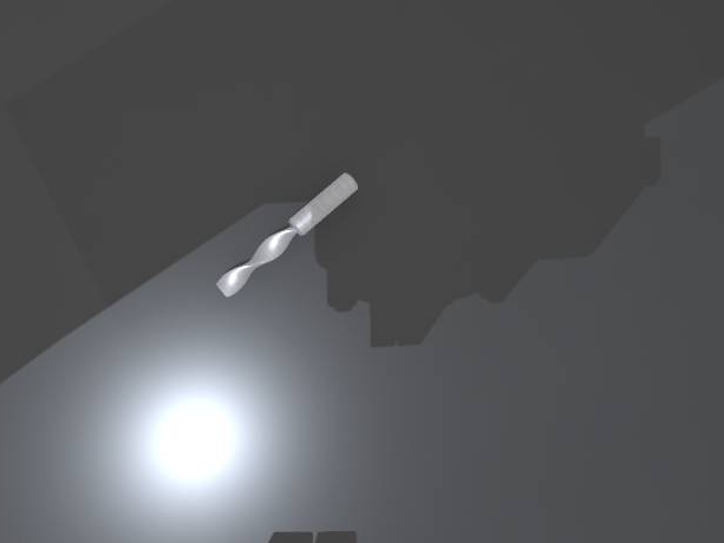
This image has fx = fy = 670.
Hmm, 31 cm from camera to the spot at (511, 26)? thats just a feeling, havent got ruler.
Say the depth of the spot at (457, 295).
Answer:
roughly 29.3 cm
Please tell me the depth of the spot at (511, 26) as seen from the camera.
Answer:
roughly 30.1 cm
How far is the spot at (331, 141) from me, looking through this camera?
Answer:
roughly 28.9 cm
